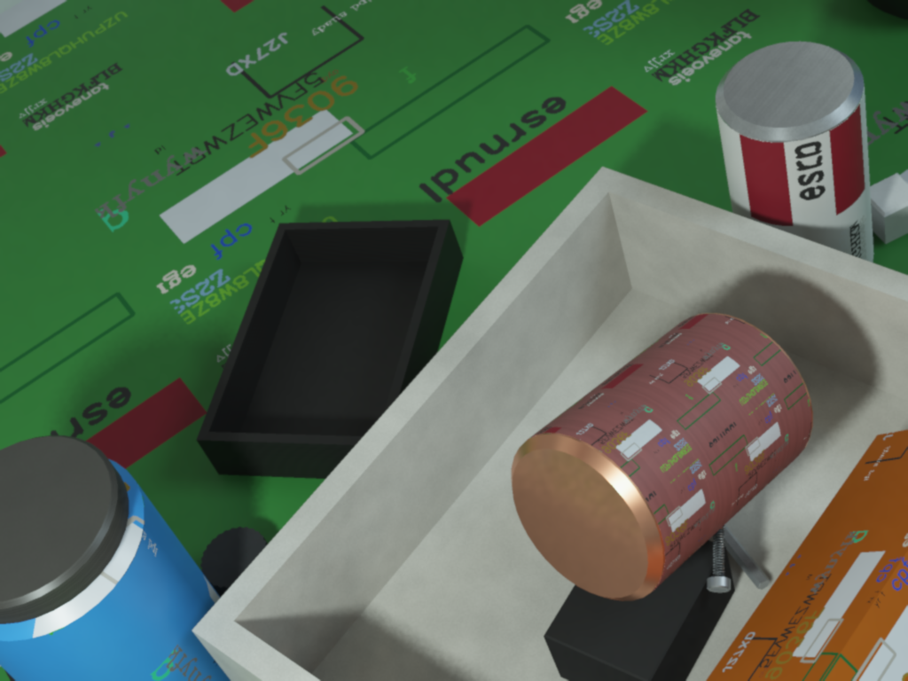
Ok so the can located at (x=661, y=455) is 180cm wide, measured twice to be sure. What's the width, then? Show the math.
180cm can't be right, so I'll go by the picture.
Distance from the camera ≈ 57.0 cm
Endpoints: (599, 384), (727, 522)
Size in the image = √((727 − 599)² + (522 − 384)²) = 188 px
Focal length ≈ 1470 px
True size = distance from the camera × size in the image / focal length = 57.0 × 188 / 1470 = 7.3 cm
